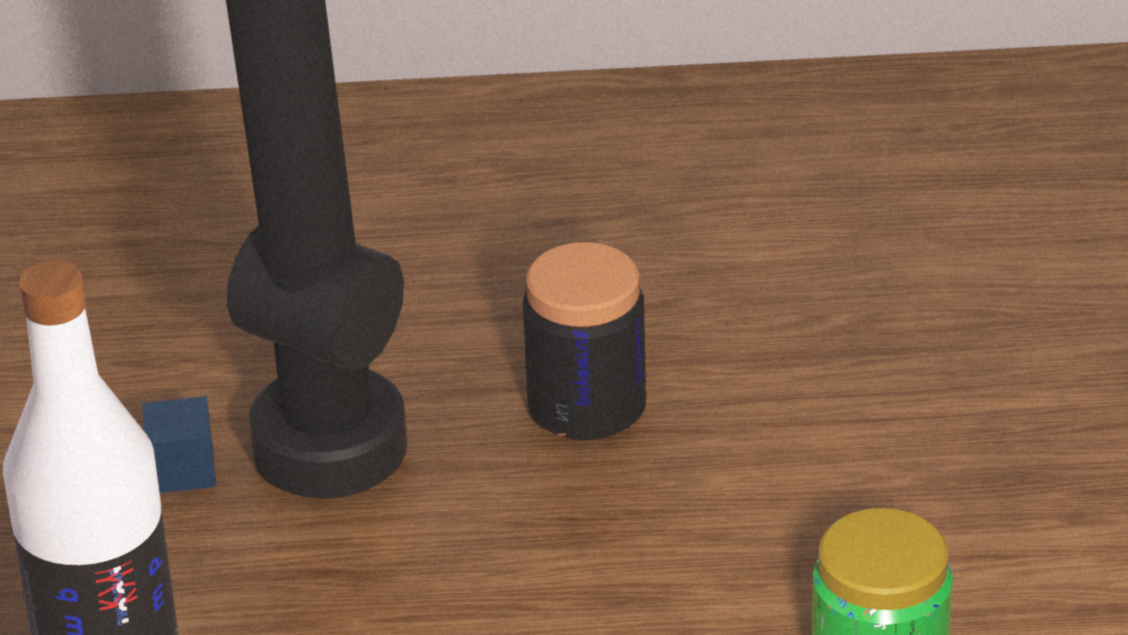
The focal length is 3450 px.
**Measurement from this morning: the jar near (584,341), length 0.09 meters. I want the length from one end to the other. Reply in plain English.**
0.09 meters end to end.

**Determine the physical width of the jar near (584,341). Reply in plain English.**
0.05 meters wide.

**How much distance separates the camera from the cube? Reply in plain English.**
The camera is 1.55 meters from the cube.

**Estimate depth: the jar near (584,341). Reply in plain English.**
It's 1.54 meters away.

